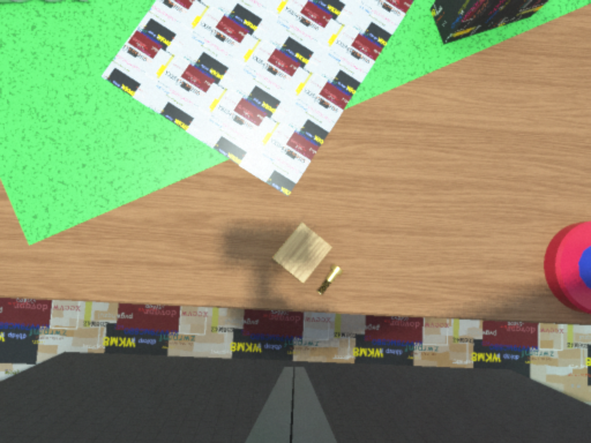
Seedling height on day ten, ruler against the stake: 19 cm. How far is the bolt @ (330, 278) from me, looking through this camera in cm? The distance between the lens and the bolt @ (330, 278) is 41.1 cm.
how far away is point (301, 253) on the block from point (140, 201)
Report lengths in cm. Straight-line distance, point (301, 253) on the block to point (140, 201): 16.1 cm.
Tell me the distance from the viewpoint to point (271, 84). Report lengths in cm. Relative to the camera, point (271, 84) sits at a depth of 43.2 cm.
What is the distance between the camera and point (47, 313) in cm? The camera depth at point (47, 313) is 117.3 cm.
